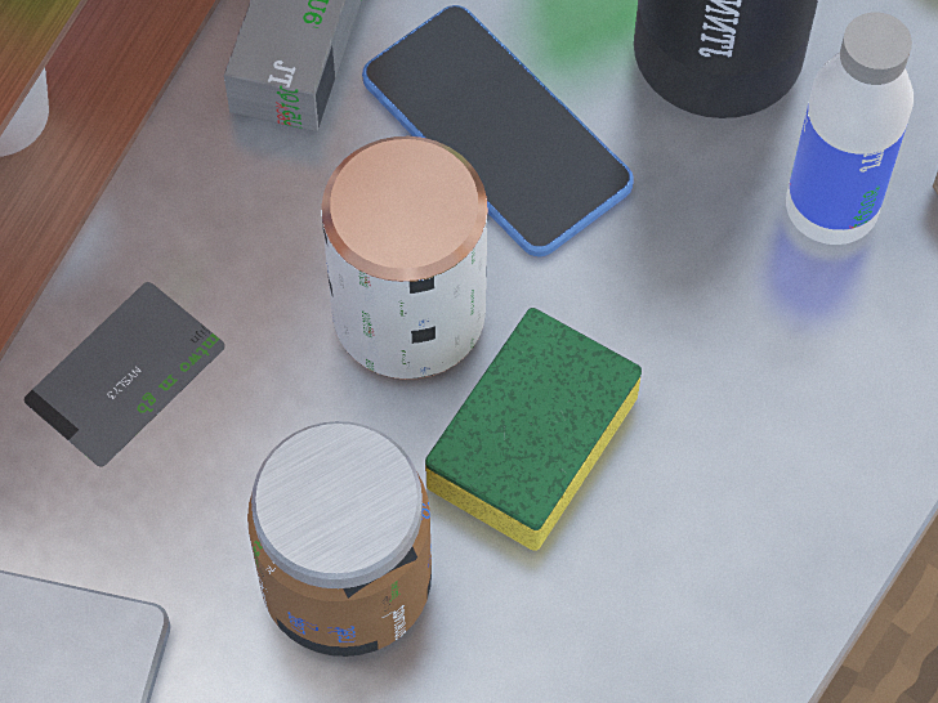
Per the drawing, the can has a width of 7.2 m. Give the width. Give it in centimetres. Roughly 7.2cm. The 7.2 m figure must have the wrong number or unit.
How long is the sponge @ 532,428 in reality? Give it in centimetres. 9.9cm.
